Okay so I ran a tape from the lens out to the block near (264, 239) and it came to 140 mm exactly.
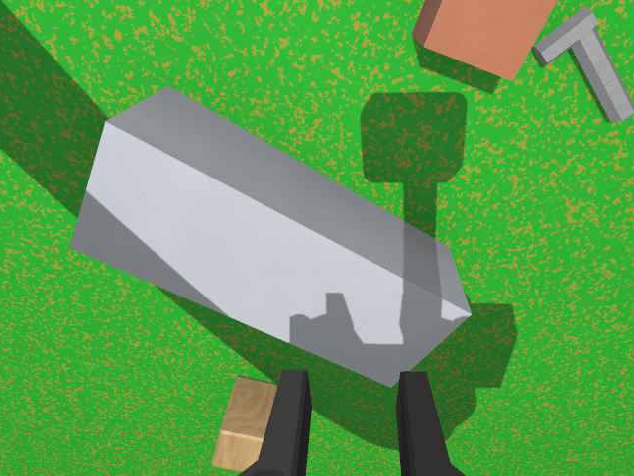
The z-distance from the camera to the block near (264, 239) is 140 mm.
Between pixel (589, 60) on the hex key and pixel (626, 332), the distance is 157 mm.
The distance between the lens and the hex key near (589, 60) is 134 mm.
